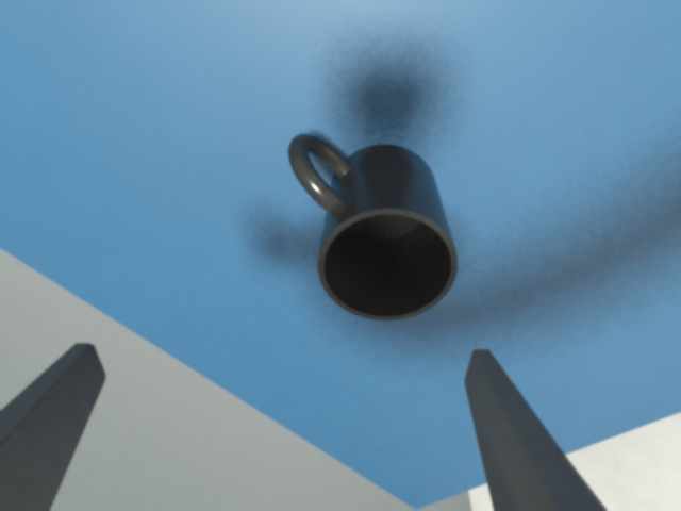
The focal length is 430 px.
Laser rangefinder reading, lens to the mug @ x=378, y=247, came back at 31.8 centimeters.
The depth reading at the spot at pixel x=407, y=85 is 26.7 centimeters.
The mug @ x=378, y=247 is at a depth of 31.8 centimeters.
